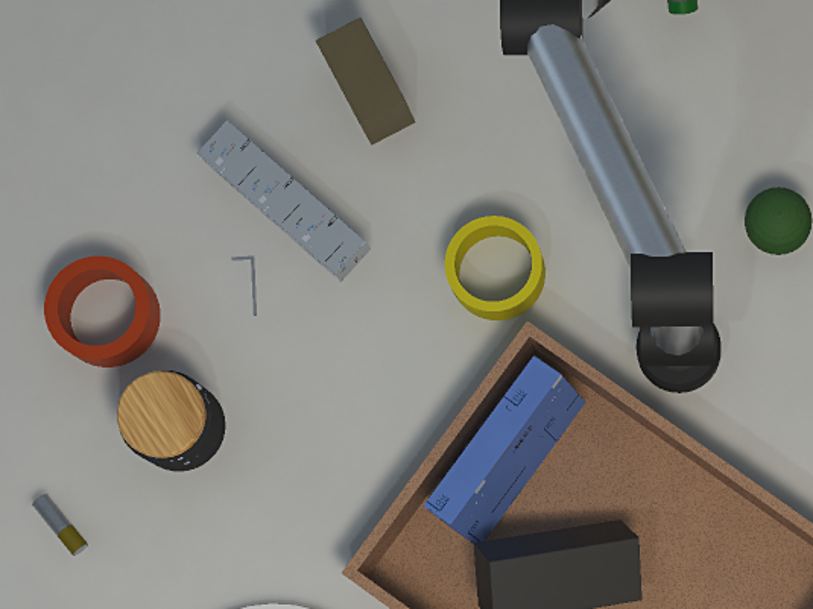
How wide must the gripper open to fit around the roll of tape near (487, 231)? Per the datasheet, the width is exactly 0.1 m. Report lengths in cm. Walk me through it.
Actual span = 10.0 cm (given)
So the width is 10.0 cm.
